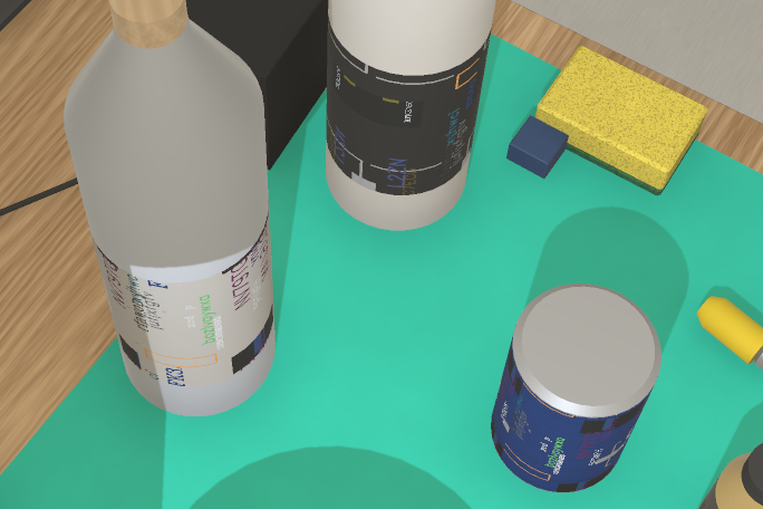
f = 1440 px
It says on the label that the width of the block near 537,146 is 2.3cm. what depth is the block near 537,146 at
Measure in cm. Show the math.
Real span ≈ 2.3 cm (as stated)
Edges: (515, 135), (558, 158)
Span in the image = √((558 - 515)² + (158 - 135)²) = 49 px
Distance from the camera = focal length × real span / span in the image = 1440 × 2.3 / 49 = 67.6 cm
